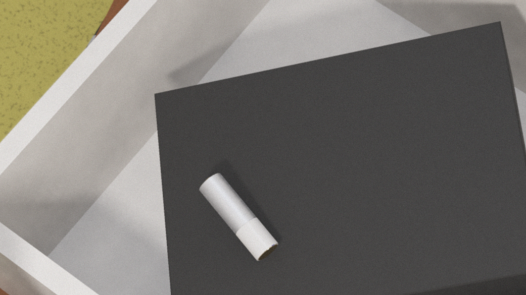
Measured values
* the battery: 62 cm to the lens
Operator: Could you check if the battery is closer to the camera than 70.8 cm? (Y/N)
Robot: Y
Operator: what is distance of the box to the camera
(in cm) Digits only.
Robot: 62.7
